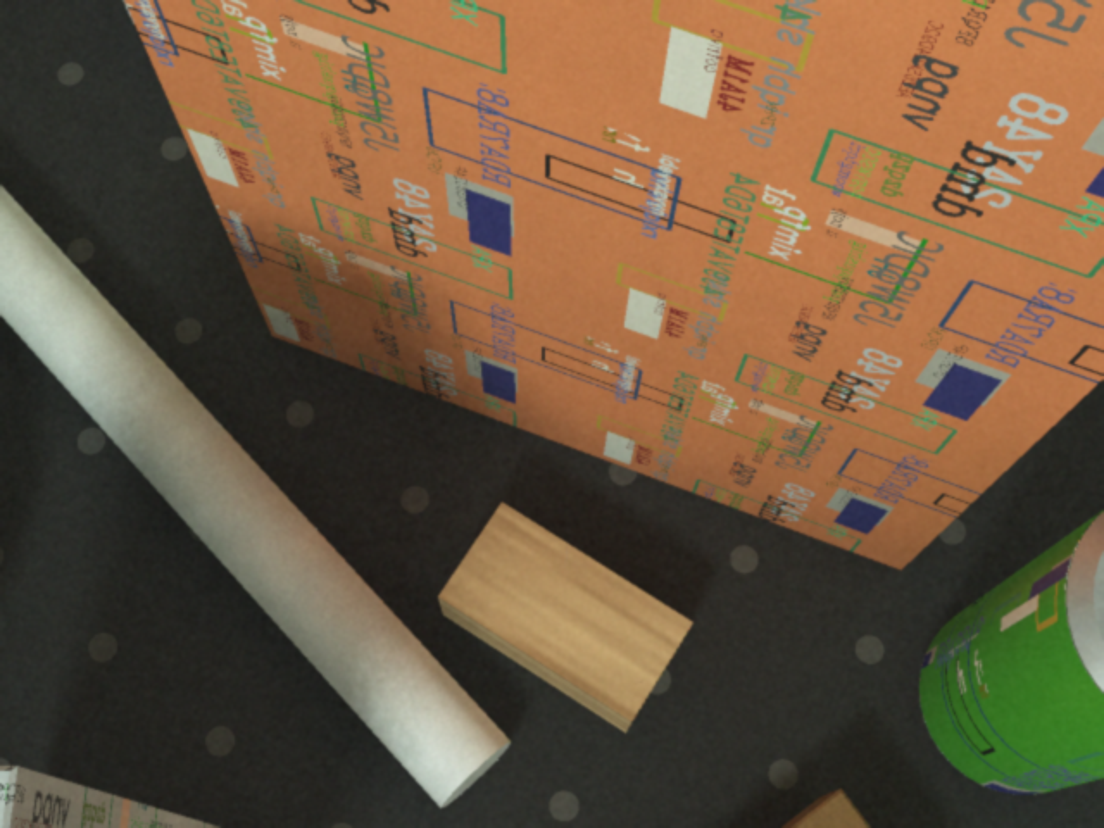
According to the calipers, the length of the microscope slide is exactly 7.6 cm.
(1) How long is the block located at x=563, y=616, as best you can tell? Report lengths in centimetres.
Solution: 6 cm
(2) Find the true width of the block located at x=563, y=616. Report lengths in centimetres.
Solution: 3.4 cm
